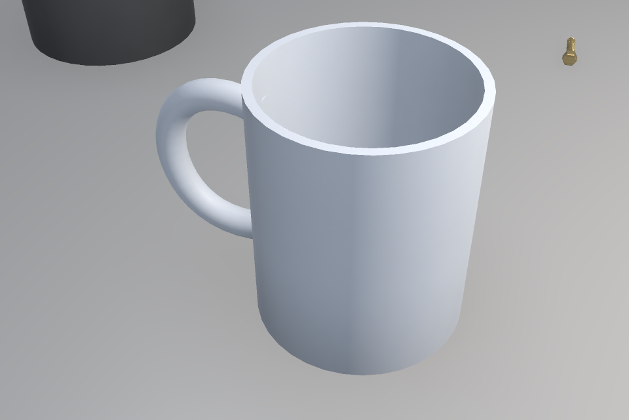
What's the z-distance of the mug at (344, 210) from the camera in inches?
8.1
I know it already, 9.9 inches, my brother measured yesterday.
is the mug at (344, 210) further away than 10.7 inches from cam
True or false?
false
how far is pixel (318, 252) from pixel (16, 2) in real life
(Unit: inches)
15.3
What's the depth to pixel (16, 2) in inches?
21.8
